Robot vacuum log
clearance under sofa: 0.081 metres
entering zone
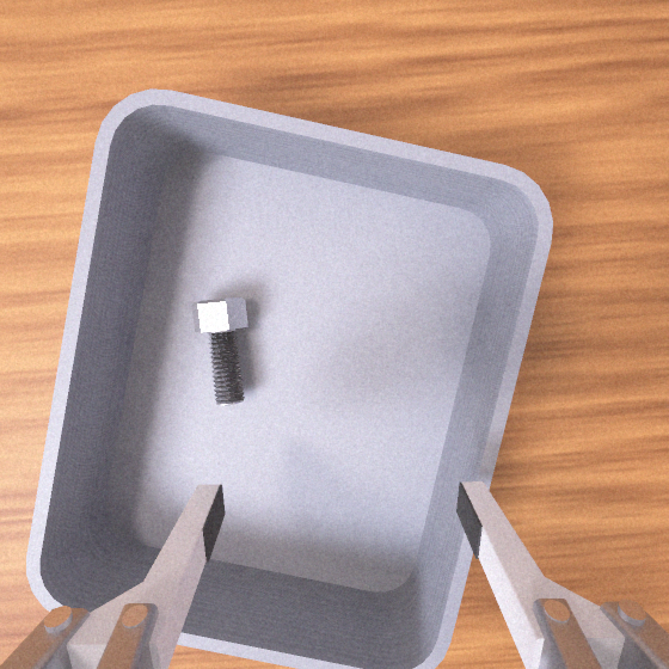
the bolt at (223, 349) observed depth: 0.163 metres
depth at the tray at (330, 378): 0.178 metres
